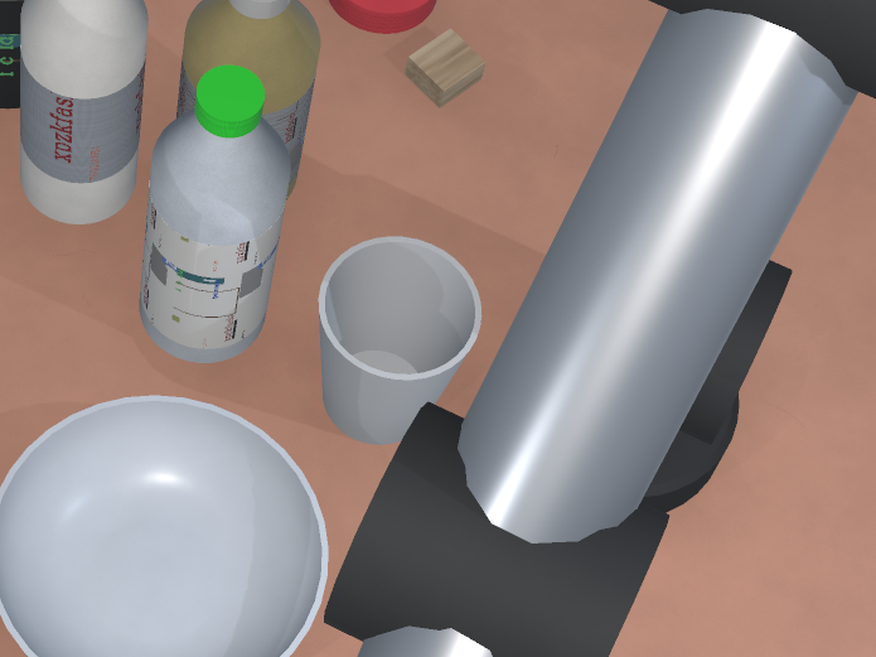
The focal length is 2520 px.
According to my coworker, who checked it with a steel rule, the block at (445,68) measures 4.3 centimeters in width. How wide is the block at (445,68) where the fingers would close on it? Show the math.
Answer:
True size = 4.3 cm, as given
There's nothing to calculate: the width is 4.3 cm.
